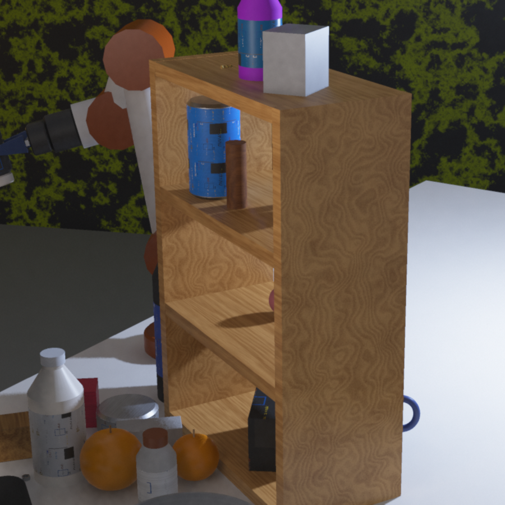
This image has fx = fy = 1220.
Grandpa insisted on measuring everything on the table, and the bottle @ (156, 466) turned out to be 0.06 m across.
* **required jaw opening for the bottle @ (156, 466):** 0.06 m
